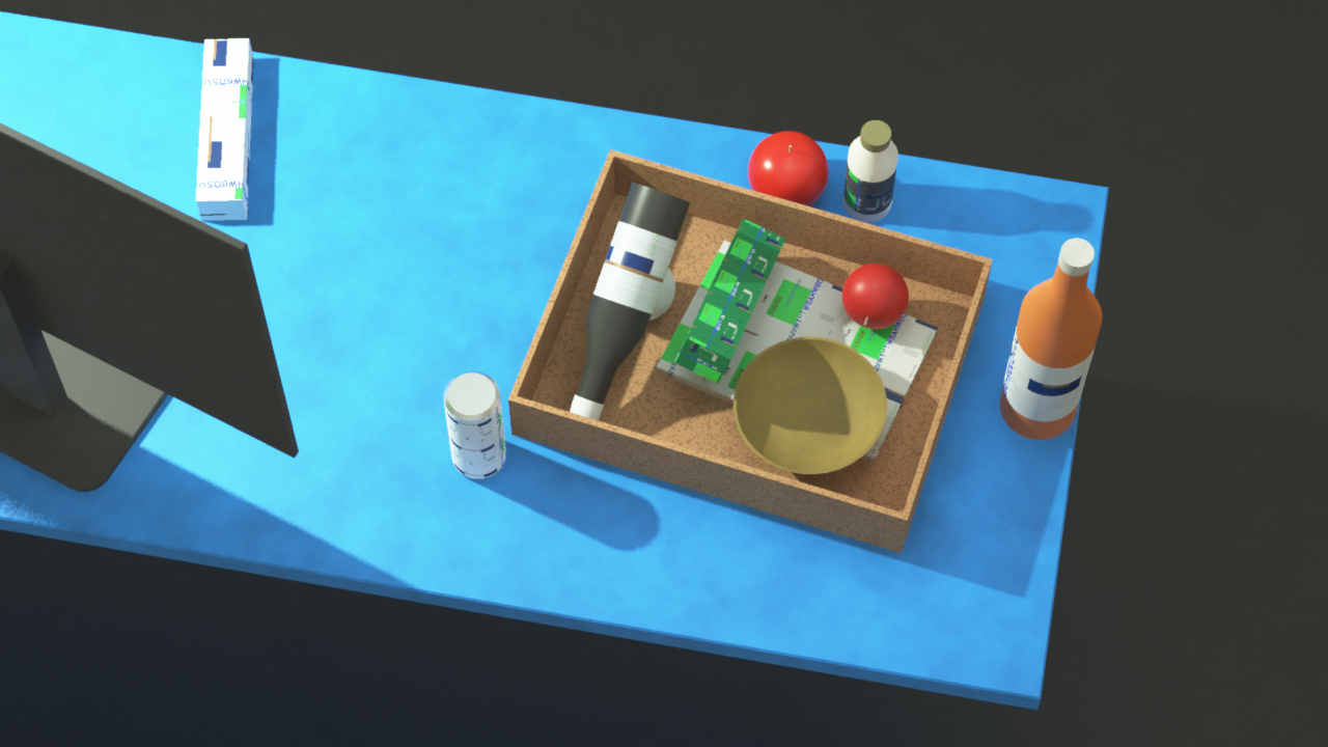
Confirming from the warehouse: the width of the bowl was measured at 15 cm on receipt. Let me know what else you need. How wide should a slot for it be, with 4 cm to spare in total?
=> 19 cm.
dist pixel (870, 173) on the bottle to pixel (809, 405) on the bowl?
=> Around 24 cm.
